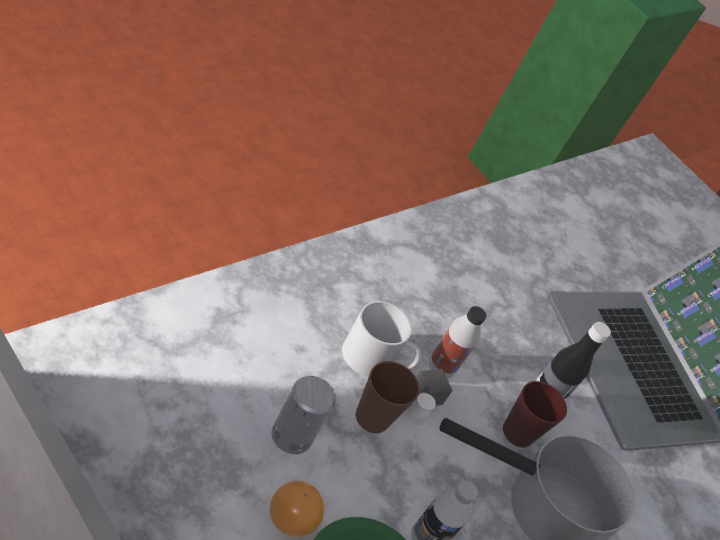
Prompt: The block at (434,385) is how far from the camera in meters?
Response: about 1.58 metres

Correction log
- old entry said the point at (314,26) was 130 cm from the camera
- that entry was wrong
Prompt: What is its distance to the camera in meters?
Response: about 3.59 metres

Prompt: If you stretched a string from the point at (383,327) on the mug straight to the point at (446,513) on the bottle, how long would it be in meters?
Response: about 0.39 metres

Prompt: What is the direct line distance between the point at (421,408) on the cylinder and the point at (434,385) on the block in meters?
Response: about 0.06 metres

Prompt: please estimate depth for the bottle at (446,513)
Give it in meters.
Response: about 1.35 metres

